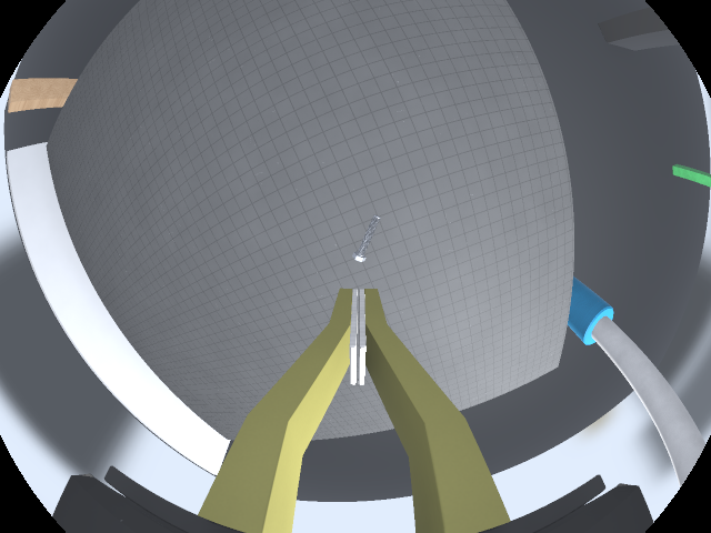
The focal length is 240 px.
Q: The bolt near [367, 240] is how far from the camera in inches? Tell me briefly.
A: 9.7 inches from the camera.
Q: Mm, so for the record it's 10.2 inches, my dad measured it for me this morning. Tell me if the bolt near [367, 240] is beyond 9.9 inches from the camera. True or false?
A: true
